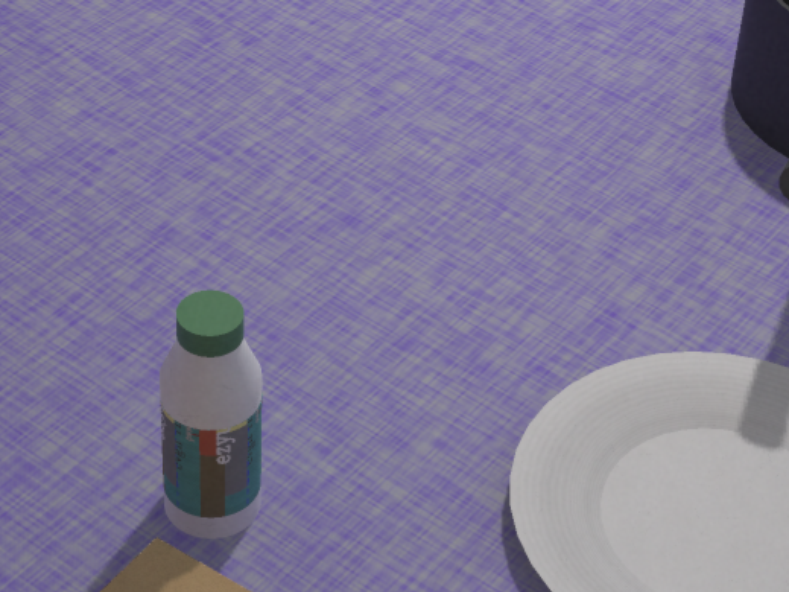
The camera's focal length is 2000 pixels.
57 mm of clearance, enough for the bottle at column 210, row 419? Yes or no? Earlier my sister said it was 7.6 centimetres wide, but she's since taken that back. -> yes
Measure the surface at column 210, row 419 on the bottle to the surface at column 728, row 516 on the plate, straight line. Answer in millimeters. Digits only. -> 265
